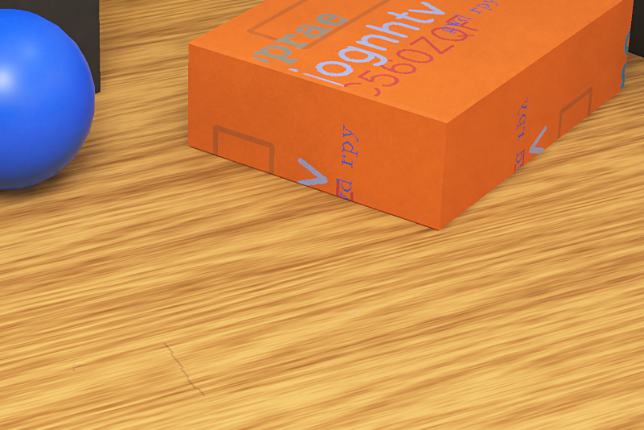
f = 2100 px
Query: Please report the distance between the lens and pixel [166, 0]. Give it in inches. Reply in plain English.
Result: Pixel [166, 0] sits about 23.9 inches away.
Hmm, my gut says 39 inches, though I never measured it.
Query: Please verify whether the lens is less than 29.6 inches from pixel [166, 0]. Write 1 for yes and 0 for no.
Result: 1
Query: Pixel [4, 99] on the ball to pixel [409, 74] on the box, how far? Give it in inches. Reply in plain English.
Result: My estimate is 3.8 inches.
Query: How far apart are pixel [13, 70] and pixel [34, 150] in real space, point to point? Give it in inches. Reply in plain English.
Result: Just about 0.8 inches.
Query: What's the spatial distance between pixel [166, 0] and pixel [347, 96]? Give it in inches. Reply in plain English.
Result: Just about 5.2 inches.
